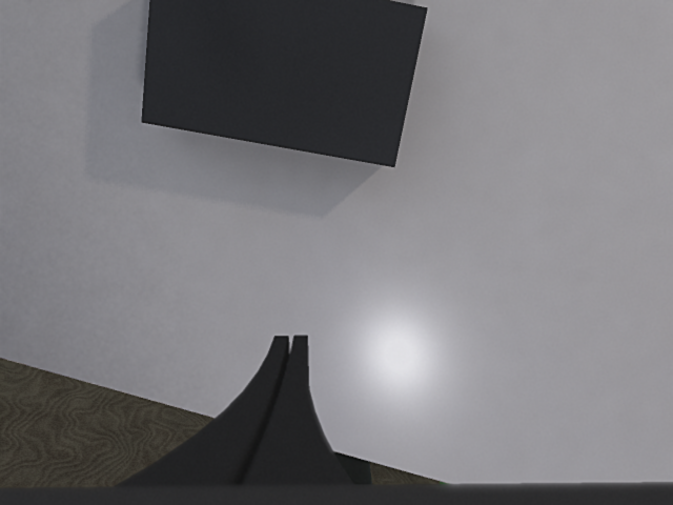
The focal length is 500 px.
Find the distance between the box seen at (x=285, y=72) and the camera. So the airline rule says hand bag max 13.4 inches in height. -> approximately 7.4 inches
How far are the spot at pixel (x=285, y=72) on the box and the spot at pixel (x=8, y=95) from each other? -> approximately 4.8 inches
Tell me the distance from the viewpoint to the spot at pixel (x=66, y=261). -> approximately 9.2 inches
